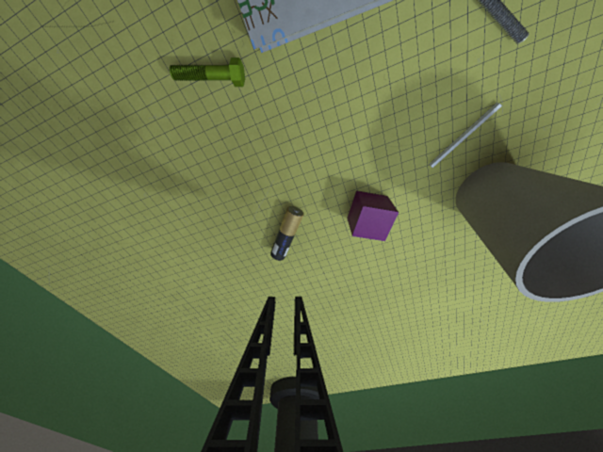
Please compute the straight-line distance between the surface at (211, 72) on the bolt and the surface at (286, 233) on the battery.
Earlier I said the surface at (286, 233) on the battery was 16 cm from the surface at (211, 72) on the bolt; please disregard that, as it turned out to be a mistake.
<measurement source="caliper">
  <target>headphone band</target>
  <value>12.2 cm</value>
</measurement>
Just about 11.6 cm.
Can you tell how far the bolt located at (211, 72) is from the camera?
13.1 cm from the camera.
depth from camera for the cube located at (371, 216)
About 16.3 cm from the camera.
